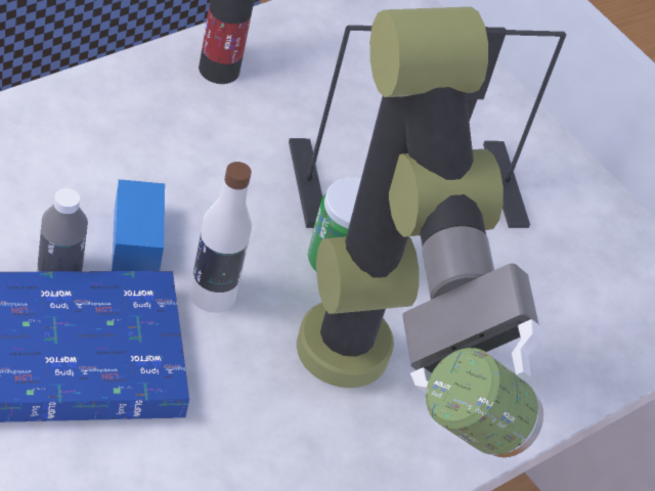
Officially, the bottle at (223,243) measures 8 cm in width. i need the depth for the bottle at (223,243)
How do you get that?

Actual size ≈ 8.0 cm (your figure)
Endpoints: (200, 231), (247, 242)
Size in pixels = sqrt((247 - 200)^2 + (242 - 231)^2) = 48 px
Focal length ≈ 1700 px
Depth = focal length * actual size / size in pixels = 1700 * 8.0 / 48 = 283.3 cm
